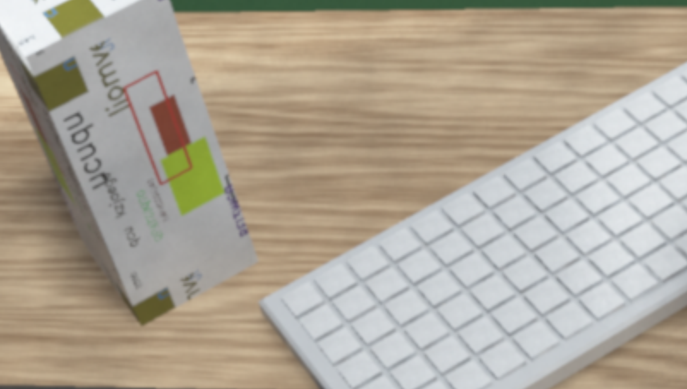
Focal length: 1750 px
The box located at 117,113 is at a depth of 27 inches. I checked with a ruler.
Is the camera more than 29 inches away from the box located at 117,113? no
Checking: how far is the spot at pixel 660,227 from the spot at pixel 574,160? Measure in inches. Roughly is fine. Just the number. 2
